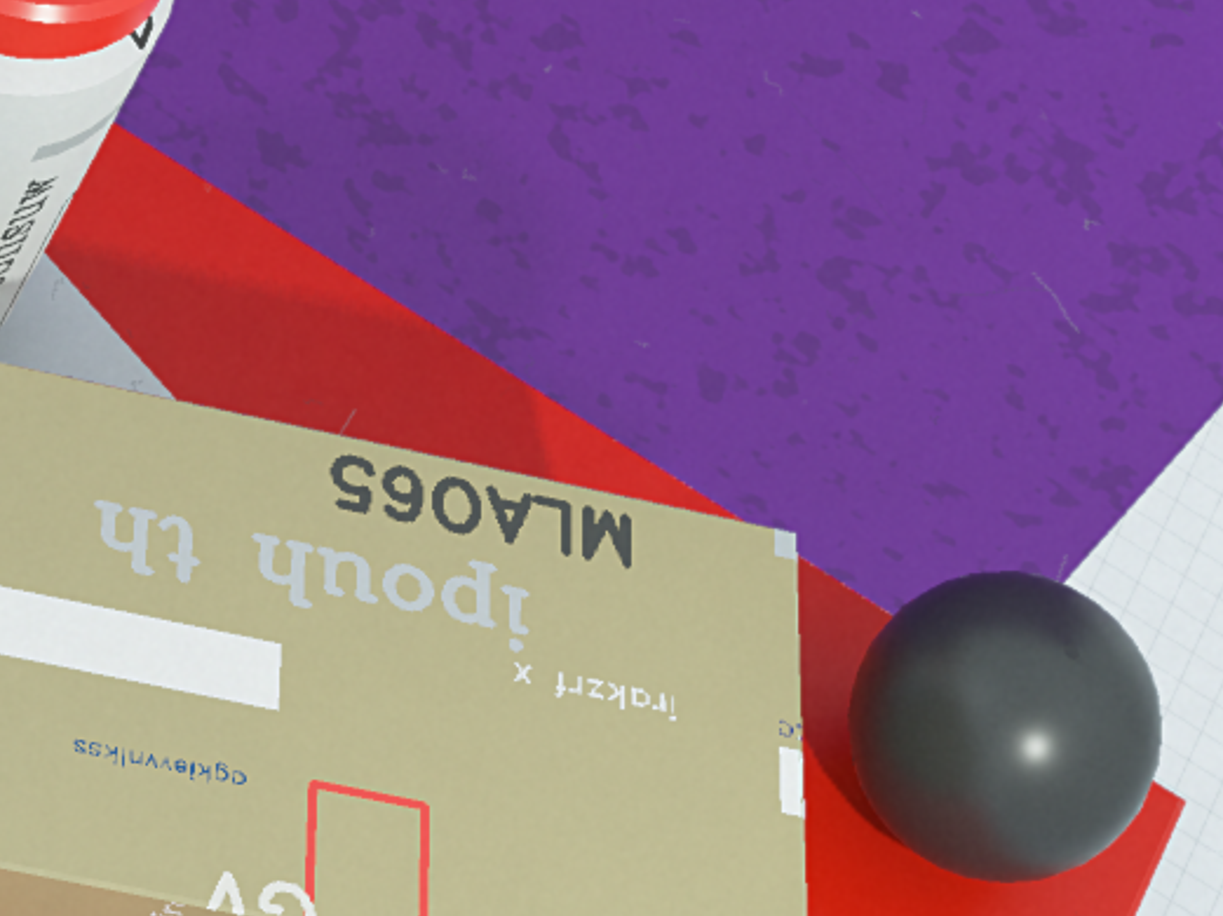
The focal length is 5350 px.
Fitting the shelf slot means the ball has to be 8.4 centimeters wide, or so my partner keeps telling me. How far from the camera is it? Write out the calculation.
Real size ≈ 5.5 cm
Edges: (893, 615), (1114, 836)
Apparent size = √((1114 - 893)² + (836 - 615)²) = 313 px
Depth = focal length × real size / apparent size = 5350 × 5.5 / 313 = 94.0 cm
